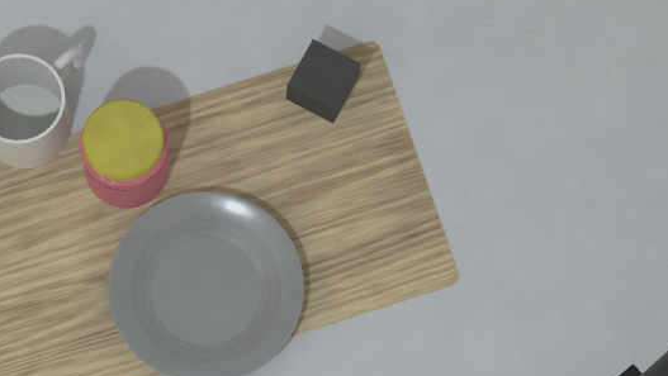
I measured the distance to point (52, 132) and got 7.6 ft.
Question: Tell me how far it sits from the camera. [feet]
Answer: 7.6 ft

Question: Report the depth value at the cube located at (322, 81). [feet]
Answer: 7.8 ft

